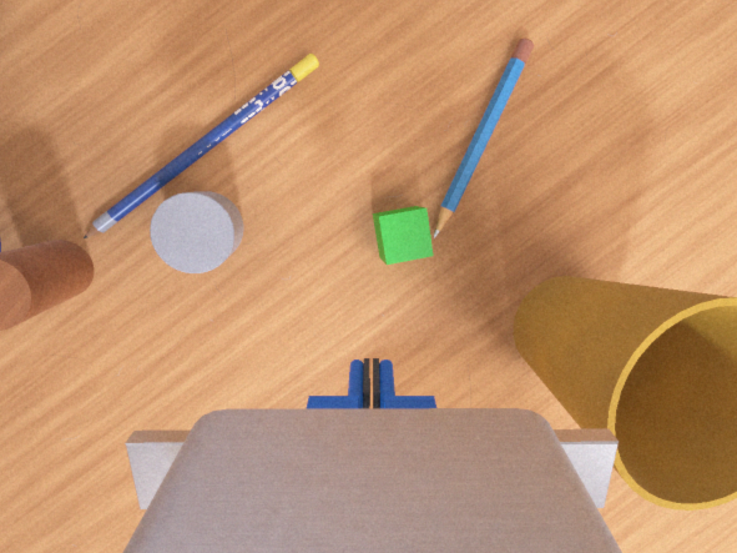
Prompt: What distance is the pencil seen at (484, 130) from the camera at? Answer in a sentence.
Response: The camera is separated from the pencil seen at (484, 130) by 25.1 cm.

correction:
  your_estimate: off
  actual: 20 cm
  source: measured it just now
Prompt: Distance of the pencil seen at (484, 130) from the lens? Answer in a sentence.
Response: The pencil seen at (484, 130) has a depth from the camera of 20 cm.

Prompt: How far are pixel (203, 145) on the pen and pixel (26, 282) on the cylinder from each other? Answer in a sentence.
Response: Measured point to point, pixel (203, 145) on the pen and pixel (26, 282) on the cylinder are 7.8 cm apart.

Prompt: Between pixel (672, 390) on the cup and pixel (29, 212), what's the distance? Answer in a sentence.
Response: The segment joining pixel (672, 390) on the cup and pixel (29, 212) has a length of 26.8 cm.

